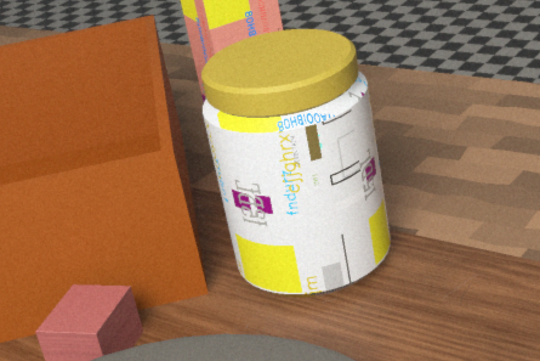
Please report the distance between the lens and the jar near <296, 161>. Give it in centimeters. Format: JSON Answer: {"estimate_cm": 51.3}
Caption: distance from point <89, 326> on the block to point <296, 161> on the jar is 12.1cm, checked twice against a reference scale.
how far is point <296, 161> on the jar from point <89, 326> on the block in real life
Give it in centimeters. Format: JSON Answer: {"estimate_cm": 12.1}
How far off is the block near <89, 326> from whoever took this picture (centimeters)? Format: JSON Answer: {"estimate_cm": 51.6}
